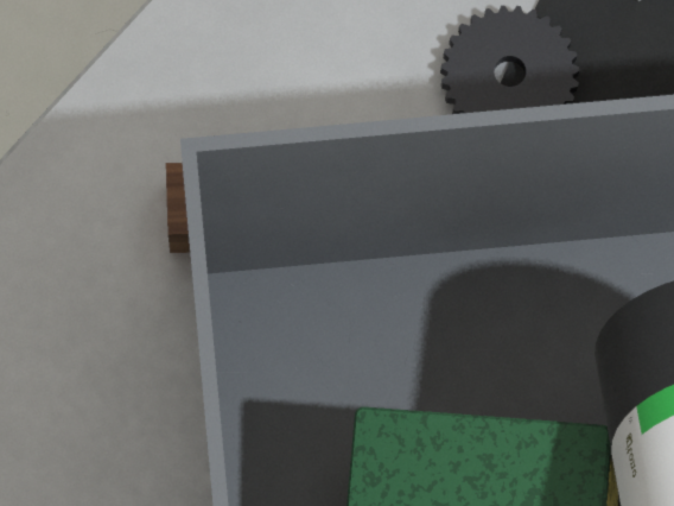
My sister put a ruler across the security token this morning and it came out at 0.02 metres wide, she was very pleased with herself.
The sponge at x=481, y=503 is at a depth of 1.3 metres.
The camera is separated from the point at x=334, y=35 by 1.42 metres.
